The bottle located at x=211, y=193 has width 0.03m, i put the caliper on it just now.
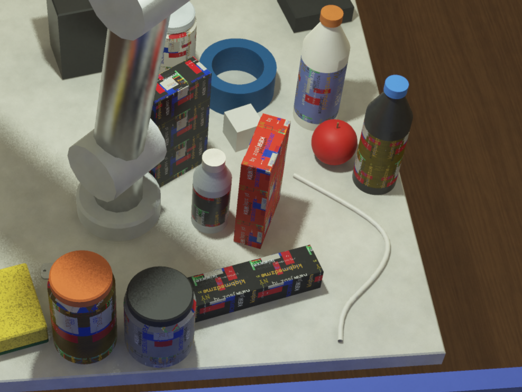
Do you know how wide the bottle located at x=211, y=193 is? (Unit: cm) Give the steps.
Real size ≈ 3.0 cm, as given
Answer: 3.0 cm
